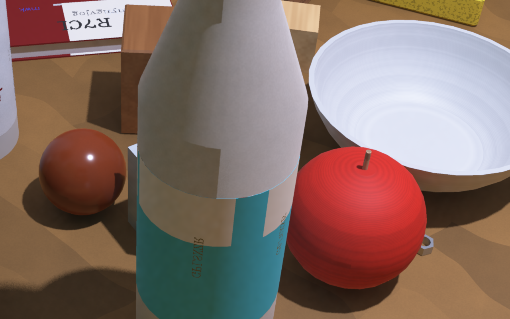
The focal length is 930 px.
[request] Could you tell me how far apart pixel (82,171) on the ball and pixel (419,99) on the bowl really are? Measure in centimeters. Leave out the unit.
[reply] 22
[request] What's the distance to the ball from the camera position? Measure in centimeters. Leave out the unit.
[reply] 44
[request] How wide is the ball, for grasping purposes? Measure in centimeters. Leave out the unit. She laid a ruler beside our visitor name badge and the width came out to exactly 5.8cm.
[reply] 4
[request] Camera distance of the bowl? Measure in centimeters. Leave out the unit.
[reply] 55
